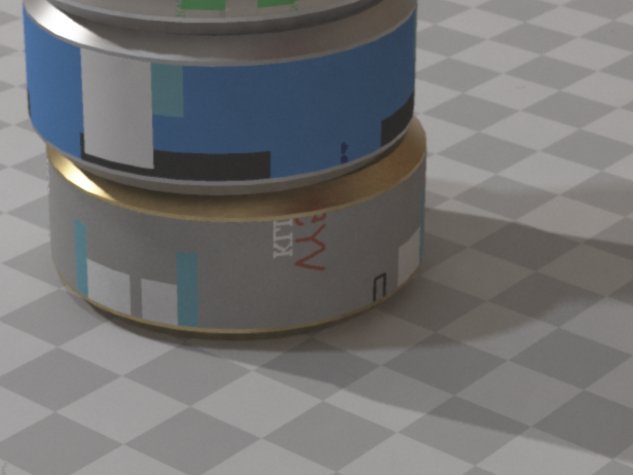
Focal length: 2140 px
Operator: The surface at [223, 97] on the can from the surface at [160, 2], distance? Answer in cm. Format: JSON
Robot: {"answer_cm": 2.3}
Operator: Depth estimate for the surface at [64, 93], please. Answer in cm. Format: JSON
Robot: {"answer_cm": 44.2}
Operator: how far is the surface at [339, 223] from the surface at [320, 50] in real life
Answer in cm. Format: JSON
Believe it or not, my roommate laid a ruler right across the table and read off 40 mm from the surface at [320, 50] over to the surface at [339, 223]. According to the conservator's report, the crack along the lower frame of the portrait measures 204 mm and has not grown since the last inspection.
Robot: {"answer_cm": 4}
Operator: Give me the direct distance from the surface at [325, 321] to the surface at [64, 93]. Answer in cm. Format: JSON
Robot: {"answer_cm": 7.4}
